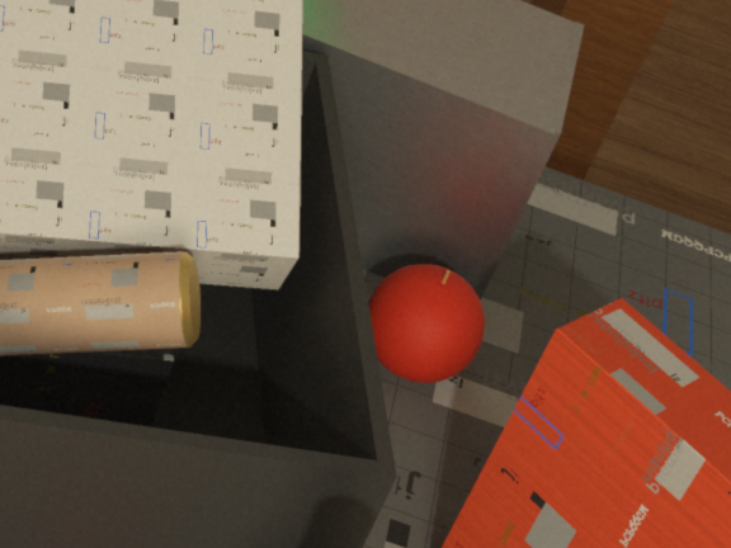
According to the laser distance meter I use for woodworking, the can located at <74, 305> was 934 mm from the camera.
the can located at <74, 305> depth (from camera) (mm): 934
